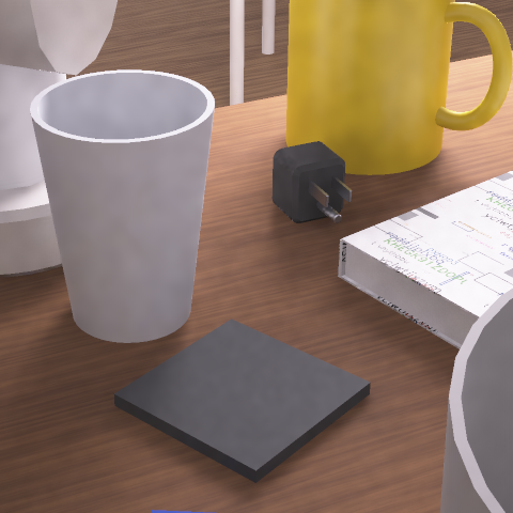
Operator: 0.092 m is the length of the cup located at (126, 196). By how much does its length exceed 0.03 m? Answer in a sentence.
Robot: Going by the figure you gave, it's 0.062 m.
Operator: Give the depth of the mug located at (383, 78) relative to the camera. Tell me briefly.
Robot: 0.517 m.
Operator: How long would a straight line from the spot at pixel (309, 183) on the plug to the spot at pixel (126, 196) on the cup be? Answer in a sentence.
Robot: It comes to 0.118 m.
